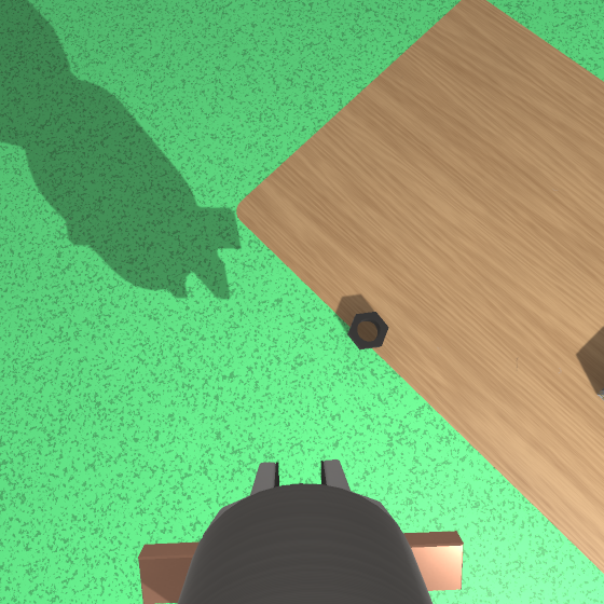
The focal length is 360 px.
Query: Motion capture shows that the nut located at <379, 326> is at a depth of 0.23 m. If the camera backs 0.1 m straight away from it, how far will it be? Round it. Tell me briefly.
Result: Going by the figure you gave, it's 0.33 m.
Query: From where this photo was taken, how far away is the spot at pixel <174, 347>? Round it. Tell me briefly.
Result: It's 0.24 m away.
